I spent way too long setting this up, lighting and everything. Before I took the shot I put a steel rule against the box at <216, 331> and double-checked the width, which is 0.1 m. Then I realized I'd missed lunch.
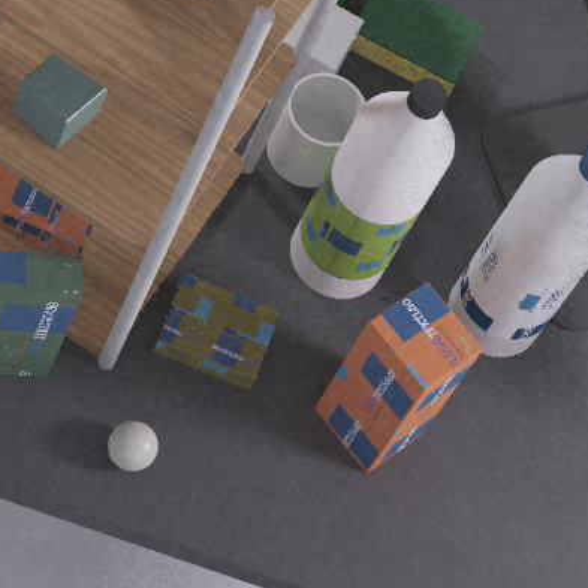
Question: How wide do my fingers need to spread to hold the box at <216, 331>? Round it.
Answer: 0.1 m

